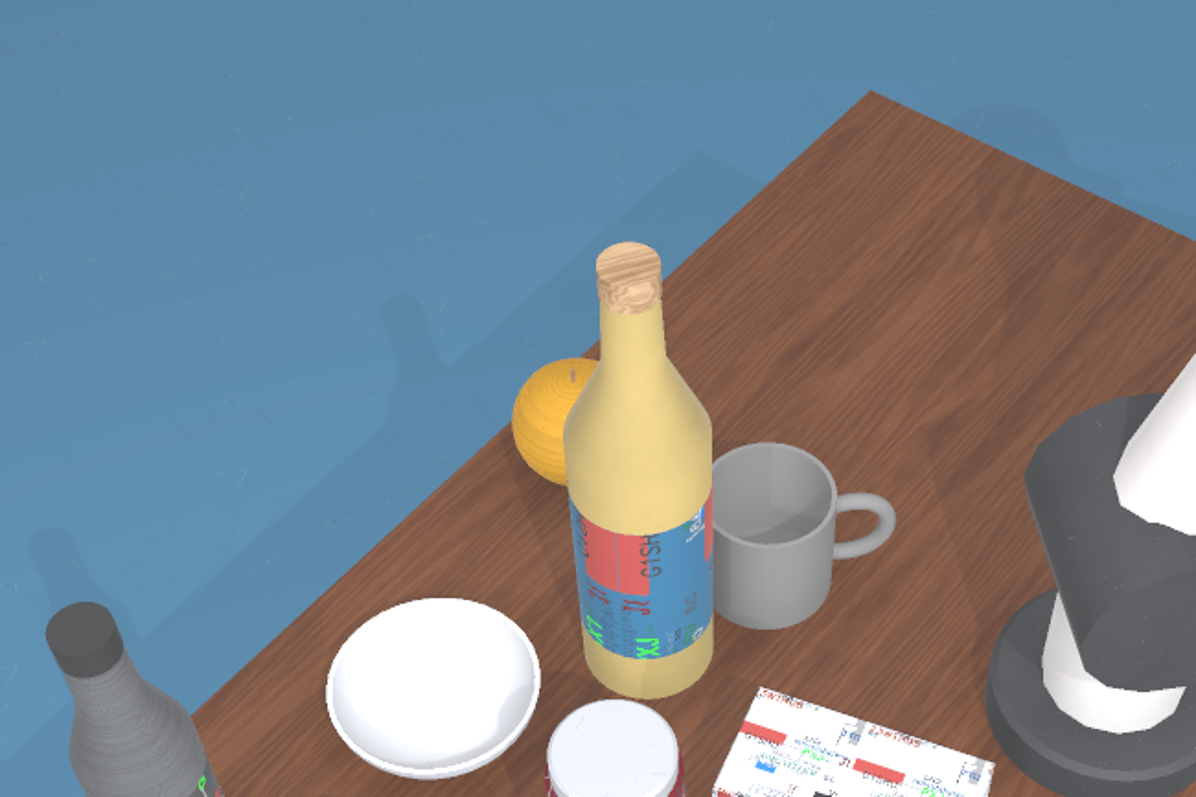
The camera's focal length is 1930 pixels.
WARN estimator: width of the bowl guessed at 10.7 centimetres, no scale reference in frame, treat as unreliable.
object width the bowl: 11.8 centimetres
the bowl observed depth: 110.9 centimetres
